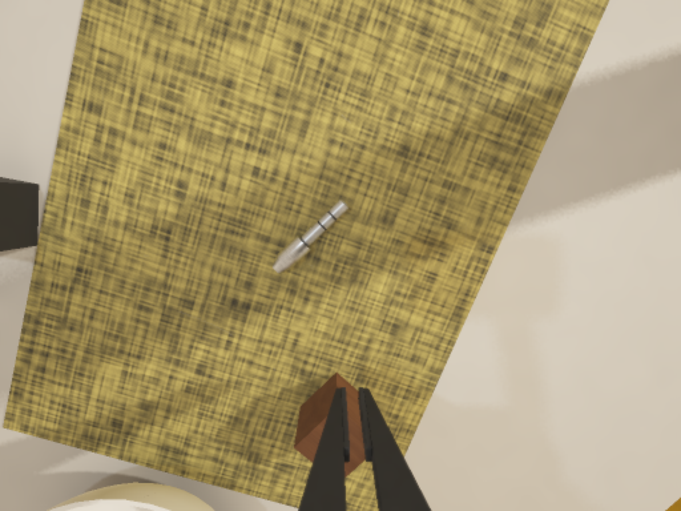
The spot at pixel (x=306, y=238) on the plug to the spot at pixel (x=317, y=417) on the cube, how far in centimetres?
9.4
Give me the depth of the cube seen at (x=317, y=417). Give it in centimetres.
16.3
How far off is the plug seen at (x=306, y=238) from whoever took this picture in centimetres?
16.2
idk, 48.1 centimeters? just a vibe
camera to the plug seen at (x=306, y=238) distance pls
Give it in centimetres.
16.2
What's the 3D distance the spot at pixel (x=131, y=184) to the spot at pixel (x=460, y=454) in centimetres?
25.3
